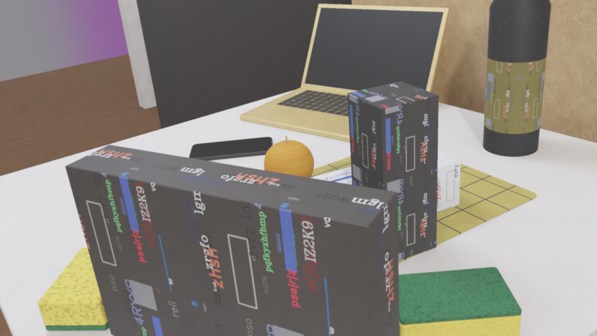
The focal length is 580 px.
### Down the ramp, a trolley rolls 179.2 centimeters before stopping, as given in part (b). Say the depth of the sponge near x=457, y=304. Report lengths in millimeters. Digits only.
554

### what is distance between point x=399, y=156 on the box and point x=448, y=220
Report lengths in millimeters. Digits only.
179

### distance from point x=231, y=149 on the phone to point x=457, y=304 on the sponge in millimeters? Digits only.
590

